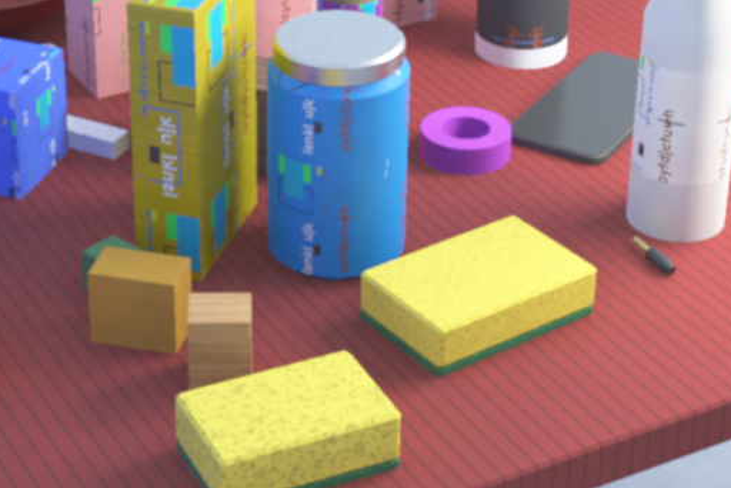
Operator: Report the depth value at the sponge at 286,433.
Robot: 1.001 m
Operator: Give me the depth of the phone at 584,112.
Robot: 1.361 m
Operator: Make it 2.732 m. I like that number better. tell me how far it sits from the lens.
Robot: 1.361 m
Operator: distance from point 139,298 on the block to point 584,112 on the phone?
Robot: 0.393 m
